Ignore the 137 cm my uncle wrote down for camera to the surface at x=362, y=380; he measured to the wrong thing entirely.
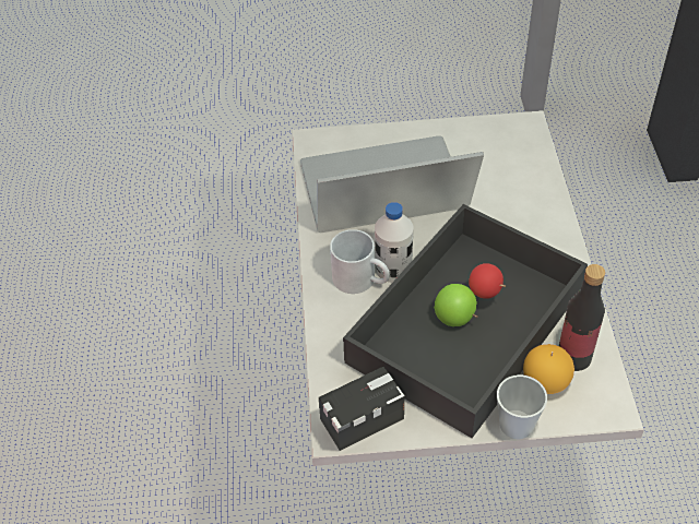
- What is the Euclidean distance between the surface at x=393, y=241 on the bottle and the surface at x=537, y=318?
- 29 cm
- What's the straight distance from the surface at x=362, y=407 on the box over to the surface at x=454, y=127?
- 77 cm
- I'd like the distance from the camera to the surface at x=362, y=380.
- 161 cm
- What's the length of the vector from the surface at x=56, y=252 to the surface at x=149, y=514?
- 93 cm
